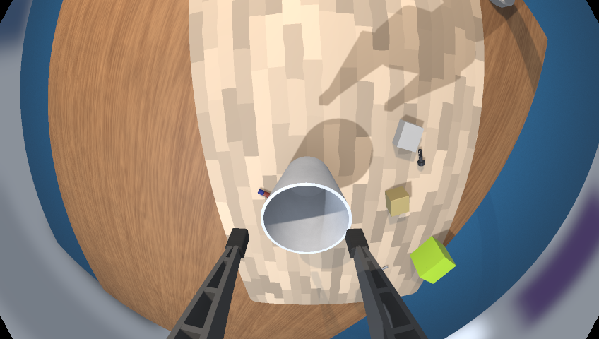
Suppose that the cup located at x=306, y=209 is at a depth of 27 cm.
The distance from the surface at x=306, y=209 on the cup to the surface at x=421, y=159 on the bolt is 17.5 cm.
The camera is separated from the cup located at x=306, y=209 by 27 cm.
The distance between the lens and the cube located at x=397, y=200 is 26.1 cm.
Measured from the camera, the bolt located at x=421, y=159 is 25.5 cm away.
